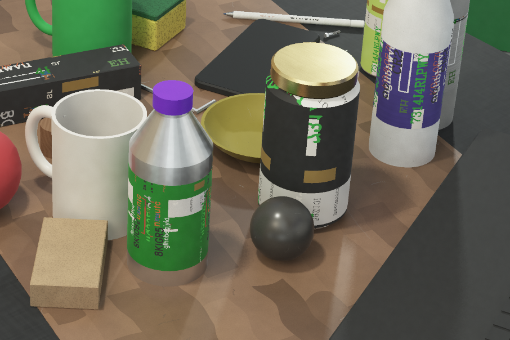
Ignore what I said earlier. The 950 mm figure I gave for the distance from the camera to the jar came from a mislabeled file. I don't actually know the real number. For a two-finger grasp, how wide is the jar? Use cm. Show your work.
Distance from the camera ≈ 121.0 cm
Opposite edges: (262, 130), (354, 140)
Apparent size = √((354 - 262)² + (140 - 130)²) = 93 px
Focal length ≈ 1500 px
True size = distance from the camera · apparent size / focal length = 121.0 · 93 / 1500 = 7.5 cm
